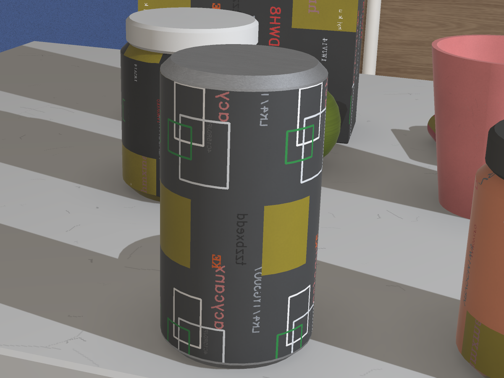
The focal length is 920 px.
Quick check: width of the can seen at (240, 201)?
Measured across, the can seen at (240, 201) comes to 2.5 inches.
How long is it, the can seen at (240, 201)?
The overall length of the can seen at (240, 201) works out to 5.2 inches.
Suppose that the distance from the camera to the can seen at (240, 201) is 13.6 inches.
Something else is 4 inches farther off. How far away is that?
It works out to 17.6 inches.
